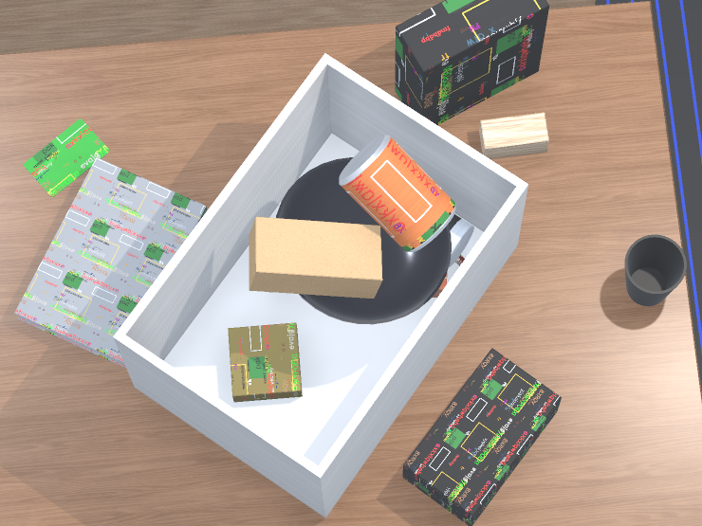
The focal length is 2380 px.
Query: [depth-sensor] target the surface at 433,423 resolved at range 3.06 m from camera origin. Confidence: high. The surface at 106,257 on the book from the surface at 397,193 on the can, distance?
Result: Approximately 0.45 m.
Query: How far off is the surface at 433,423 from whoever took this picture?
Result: 3.06 m.
